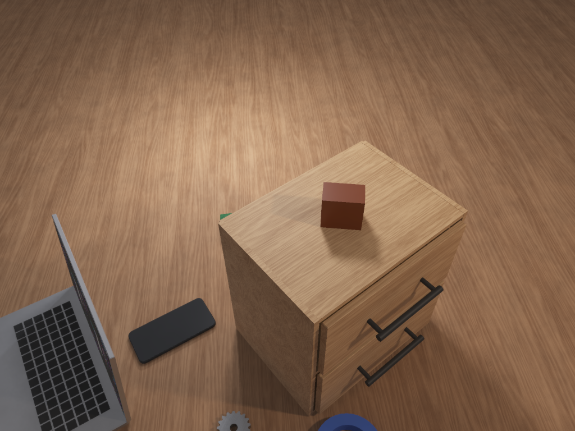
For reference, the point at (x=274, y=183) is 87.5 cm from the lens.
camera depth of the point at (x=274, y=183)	87.5 cm.
